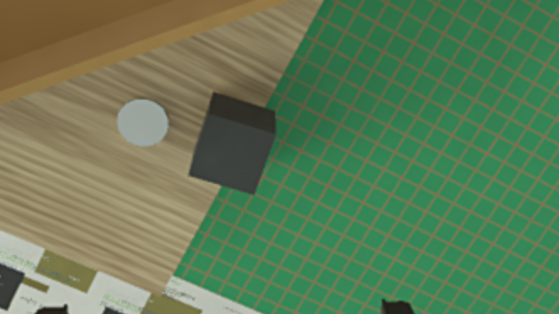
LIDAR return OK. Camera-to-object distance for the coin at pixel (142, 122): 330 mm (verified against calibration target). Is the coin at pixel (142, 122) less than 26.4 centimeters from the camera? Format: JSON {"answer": false}
